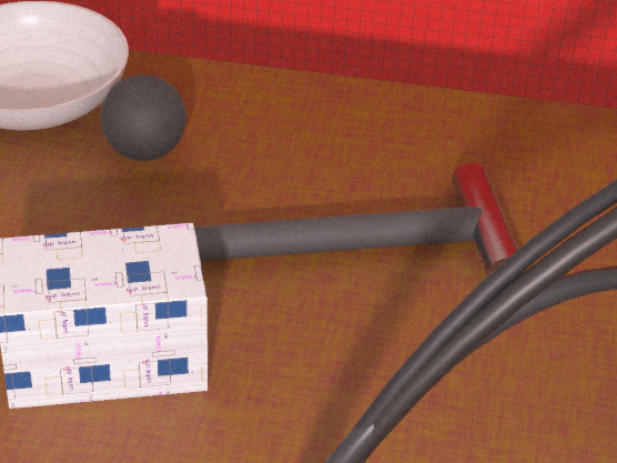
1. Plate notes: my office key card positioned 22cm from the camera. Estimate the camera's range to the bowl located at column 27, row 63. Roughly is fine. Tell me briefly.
Maybe 124cm.
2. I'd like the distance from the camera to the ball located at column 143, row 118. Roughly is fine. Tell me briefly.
Close to 110cm.
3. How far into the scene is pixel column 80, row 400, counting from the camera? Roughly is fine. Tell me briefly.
94cm from the camera.
